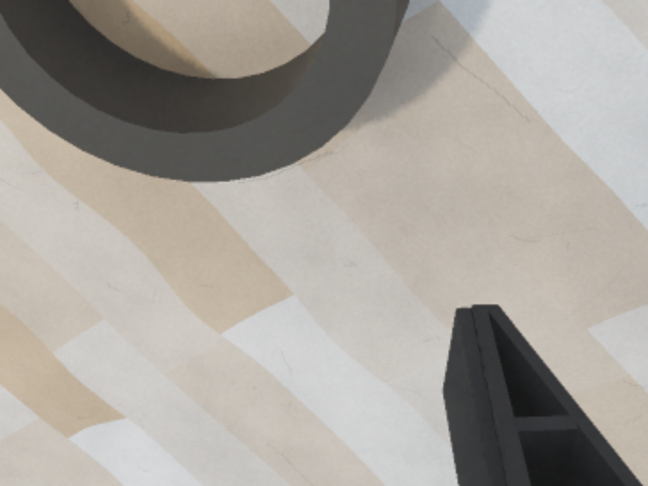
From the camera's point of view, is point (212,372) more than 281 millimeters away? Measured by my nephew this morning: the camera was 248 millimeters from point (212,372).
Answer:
Nope
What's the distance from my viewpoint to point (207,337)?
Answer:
~241 millimeters
